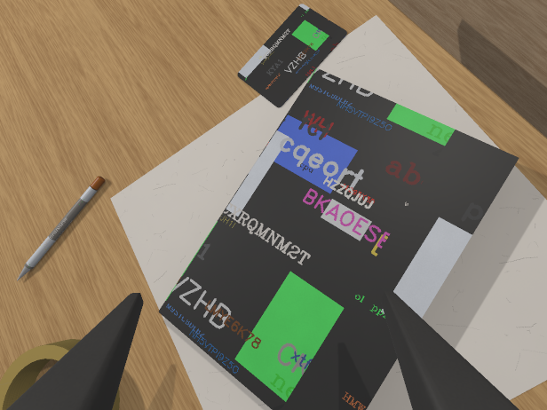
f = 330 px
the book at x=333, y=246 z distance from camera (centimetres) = 22
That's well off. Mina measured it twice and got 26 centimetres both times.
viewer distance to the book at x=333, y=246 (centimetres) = 26
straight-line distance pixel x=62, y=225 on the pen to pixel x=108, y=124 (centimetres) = 12
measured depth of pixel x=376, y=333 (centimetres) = 24
